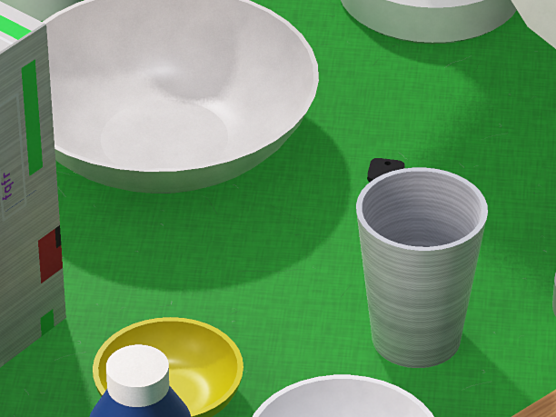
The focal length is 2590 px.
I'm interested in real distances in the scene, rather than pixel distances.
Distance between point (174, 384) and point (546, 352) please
About 0.21 metres.
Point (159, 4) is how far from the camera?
About 1.62 metres.
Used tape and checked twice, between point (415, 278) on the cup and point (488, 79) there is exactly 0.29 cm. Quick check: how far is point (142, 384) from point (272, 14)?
About 0.42 metres.
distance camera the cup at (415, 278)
About 1.38 metres.
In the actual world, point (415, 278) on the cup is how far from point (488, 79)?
That 0.29 cm doesn't fit this picture. I'd estimate 0.29 metres.
